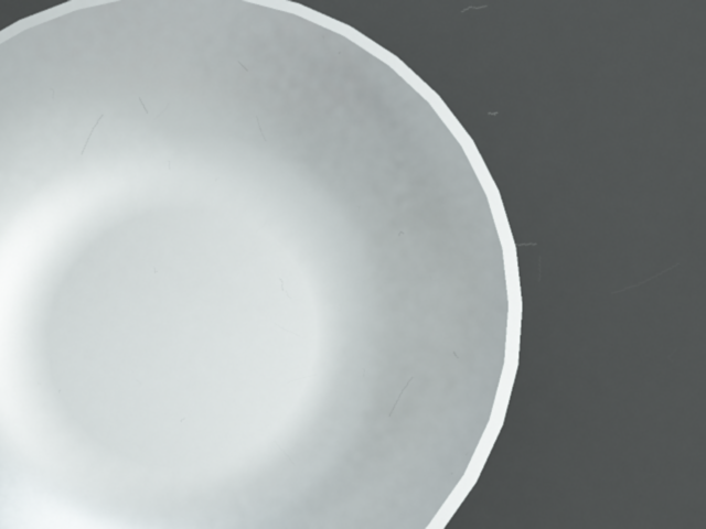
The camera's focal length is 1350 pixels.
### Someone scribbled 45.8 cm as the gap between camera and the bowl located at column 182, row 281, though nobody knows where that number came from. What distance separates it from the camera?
34.2 cm.

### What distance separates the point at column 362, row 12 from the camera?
37 cm.

